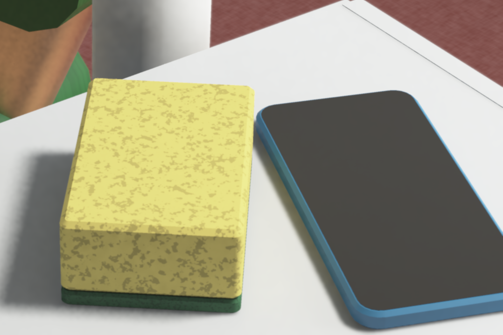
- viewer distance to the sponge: 72 cm.
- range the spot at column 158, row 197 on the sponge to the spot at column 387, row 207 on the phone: 10 cm.
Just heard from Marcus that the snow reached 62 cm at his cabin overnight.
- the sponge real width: 7 cm.
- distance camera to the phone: 76 cm.
